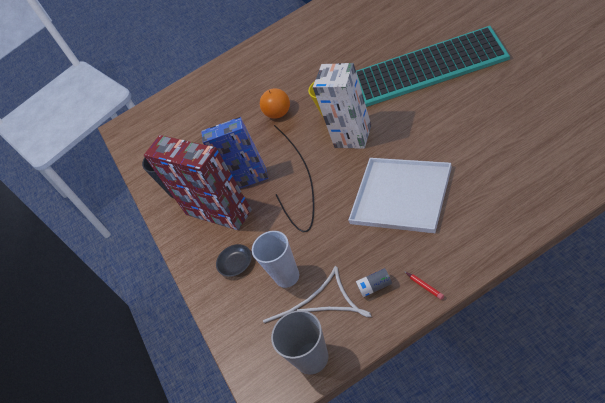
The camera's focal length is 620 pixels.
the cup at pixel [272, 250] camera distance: 124cm
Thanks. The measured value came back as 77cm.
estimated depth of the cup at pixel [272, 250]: 77cm
